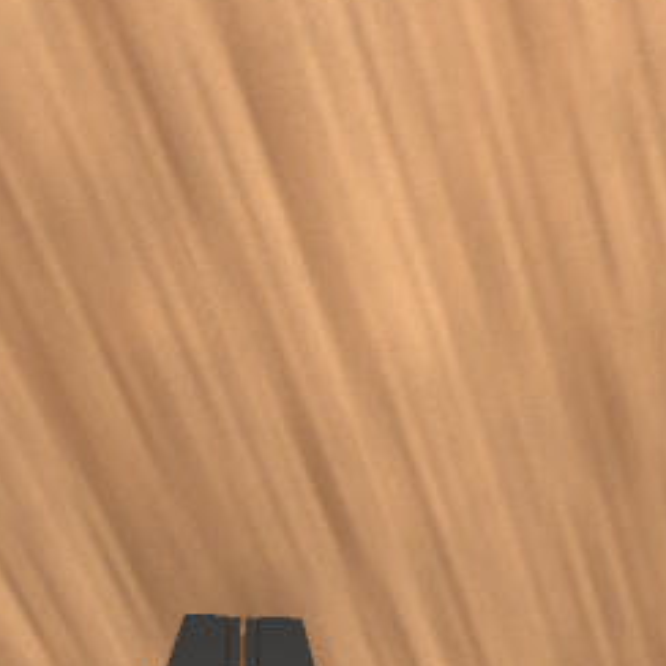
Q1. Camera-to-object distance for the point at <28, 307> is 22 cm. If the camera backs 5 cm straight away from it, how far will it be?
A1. It works out to 27 cm.

